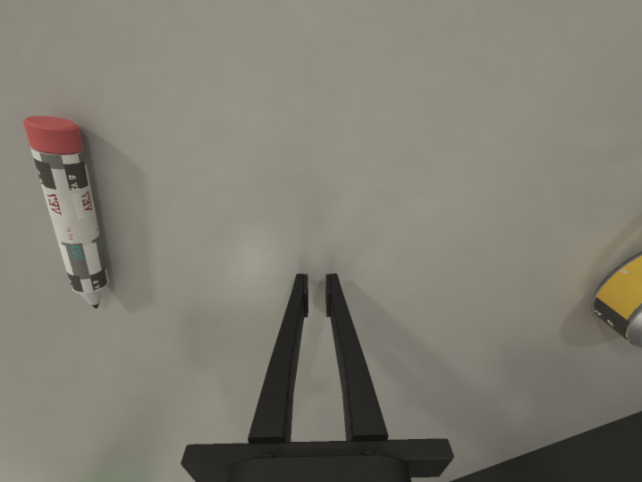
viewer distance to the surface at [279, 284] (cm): 18
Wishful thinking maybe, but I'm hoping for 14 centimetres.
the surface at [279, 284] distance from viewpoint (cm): 18
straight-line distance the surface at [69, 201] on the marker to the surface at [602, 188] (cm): 29
